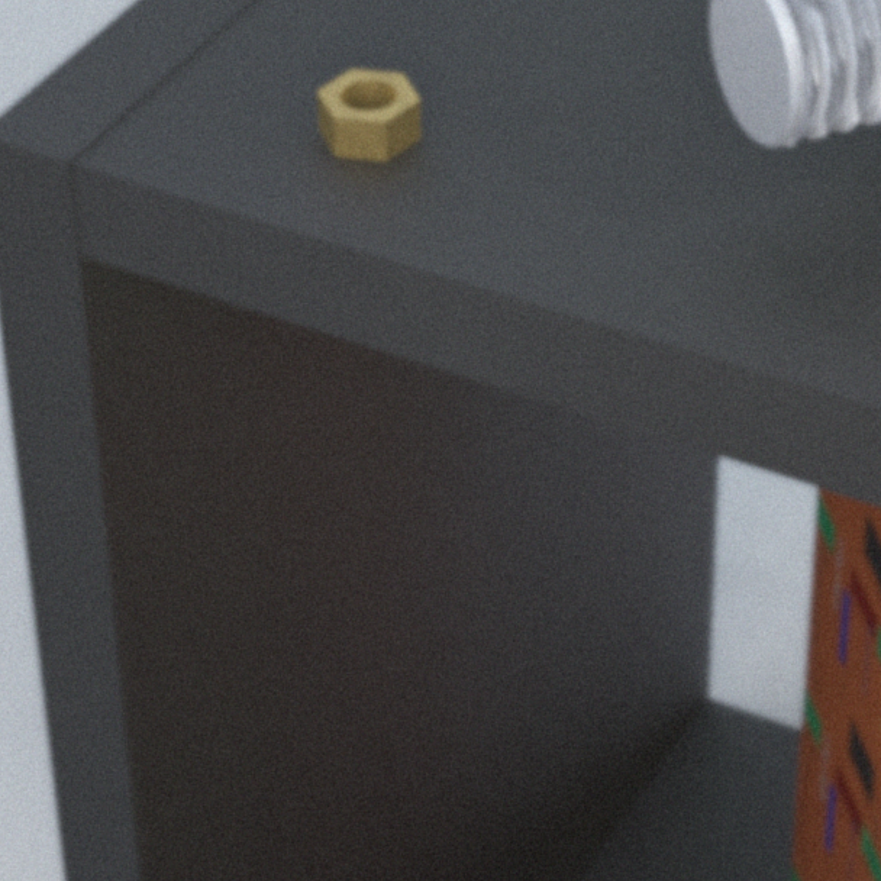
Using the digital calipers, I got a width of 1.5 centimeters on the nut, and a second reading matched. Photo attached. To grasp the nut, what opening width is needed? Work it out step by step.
Real size ≈ 1.5 cm, as given
No estimate is needed, so the answer is 1.5 cm.
